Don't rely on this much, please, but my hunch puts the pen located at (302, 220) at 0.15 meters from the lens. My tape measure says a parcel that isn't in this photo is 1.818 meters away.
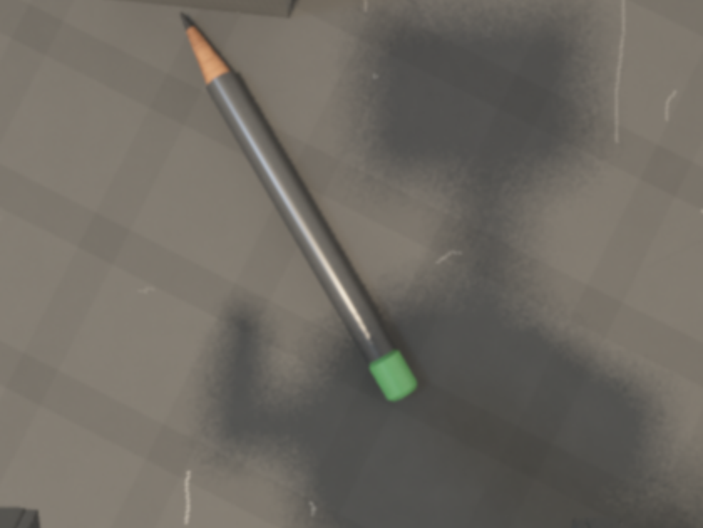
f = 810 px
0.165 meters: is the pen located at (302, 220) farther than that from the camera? yep
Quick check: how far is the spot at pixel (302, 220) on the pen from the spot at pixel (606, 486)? 0.1 meters
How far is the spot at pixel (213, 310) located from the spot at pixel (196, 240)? 0.018 meters
